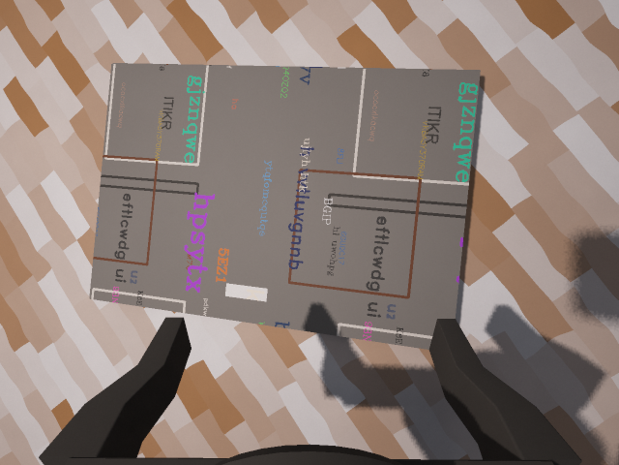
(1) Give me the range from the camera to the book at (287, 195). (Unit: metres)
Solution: 0.231 m
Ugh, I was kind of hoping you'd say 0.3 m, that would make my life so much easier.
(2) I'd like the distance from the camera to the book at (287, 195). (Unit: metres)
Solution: 0.231 m
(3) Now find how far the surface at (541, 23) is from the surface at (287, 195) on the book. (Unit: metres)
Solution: 0.181 m
